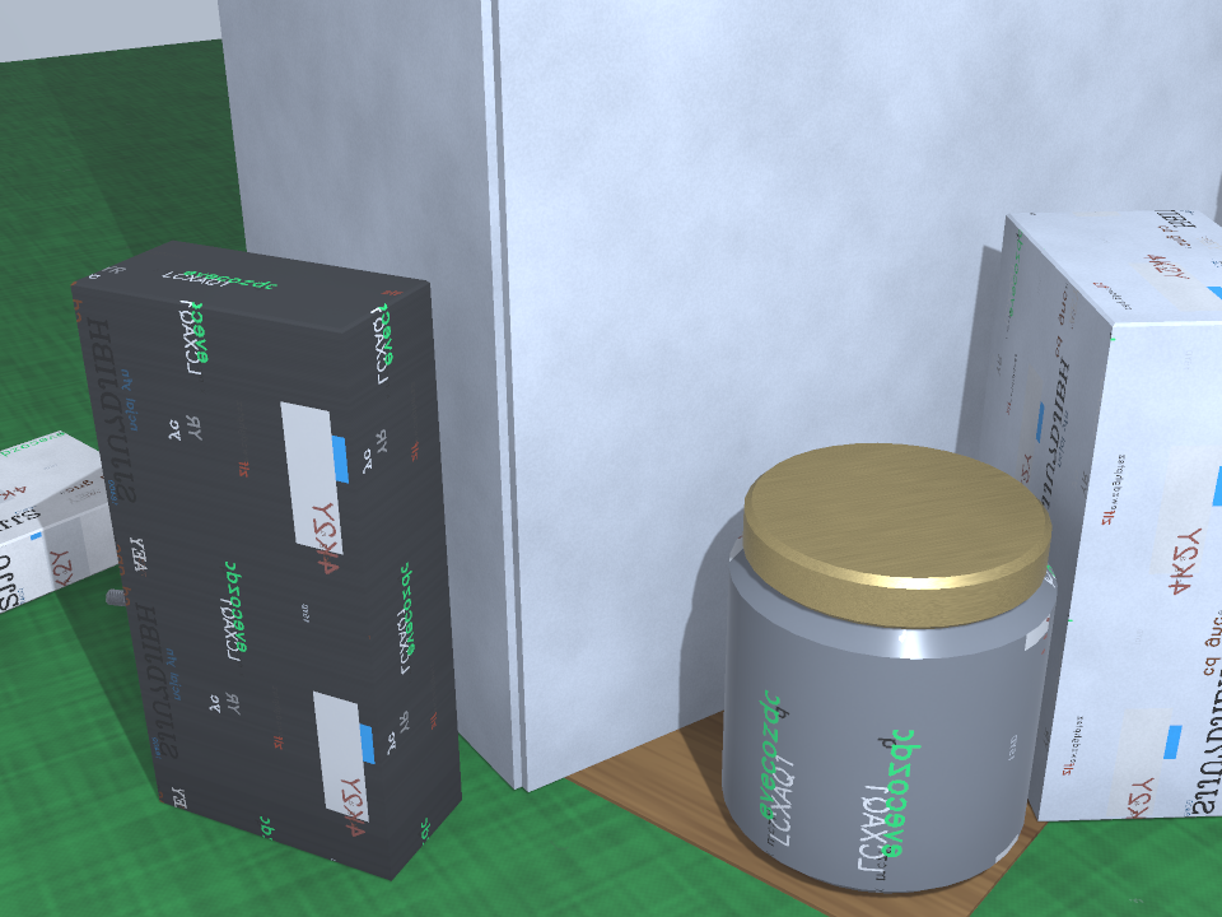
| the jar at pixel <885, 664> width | 8.5 cm |
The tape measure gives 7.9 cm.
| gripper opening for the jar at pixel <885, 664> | 7.9 cm |
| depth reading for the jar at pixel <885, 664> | 34.6 cm |
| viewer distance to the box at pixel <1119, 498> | 36.3 cm |
